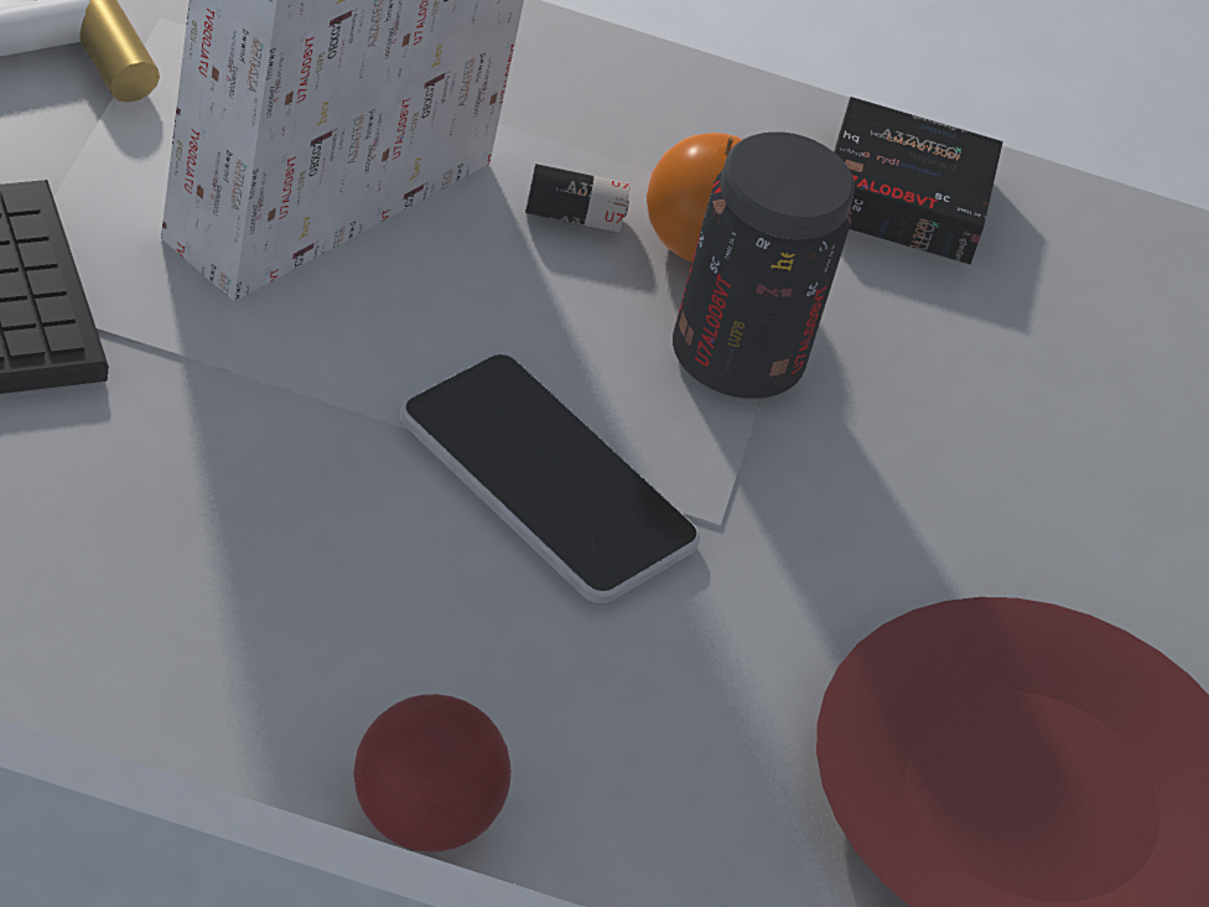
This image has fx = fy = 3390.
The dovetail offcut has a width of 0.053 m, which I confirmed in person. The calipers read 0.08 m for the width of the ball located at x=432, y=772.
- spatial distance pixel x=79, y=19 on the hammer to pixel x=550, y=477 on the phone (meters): 0.45
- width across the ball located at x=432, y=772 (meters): 0.08
